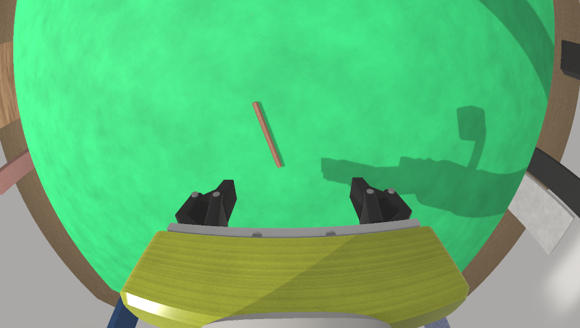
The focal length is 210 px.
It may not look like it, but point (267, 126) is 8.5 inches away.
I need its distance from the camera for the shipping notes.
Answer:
8.5 inches
